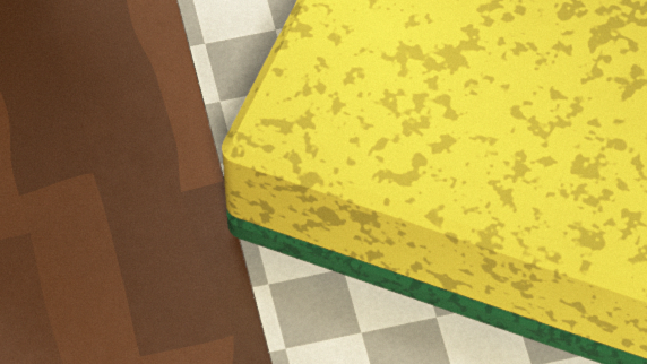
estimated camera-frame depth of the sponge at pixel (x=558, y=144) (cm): 48.2
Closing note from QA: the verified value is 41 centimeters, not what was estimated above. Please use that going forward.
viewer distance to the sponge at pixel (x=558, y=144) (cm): 41
